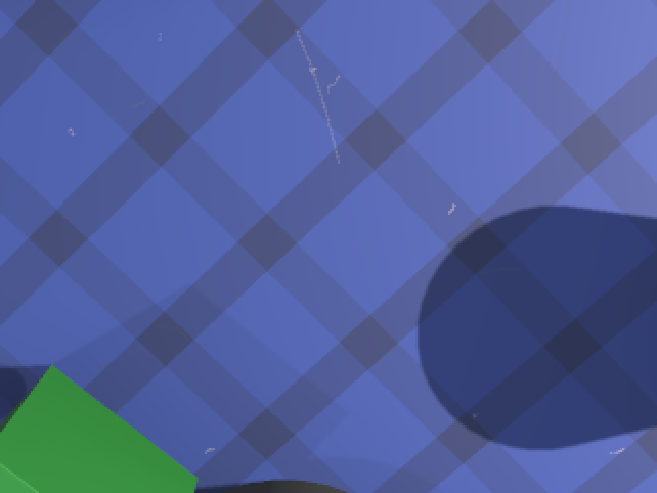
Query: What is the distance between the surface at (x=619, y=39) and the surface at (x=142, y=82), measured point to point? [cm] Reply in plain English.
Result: 14.9 centimetres
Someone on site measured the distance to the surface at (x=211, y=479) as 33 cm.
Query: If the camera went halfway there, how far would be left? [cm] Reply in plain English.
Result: That comes to 16.5 centimetres.
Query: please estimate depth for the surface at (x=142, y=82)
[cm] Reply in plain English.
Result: The depth is 29.5 centimetres.
